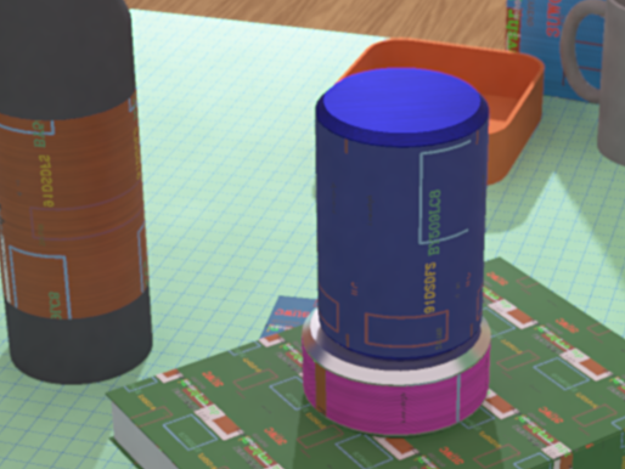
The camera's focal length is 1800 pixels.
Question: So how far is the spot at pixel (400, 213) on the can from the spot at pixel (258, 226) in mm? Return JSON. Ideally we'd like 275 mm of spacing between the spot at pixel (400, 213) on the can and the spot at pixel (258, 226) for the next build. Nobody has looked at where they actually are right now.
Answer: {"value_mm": 346}

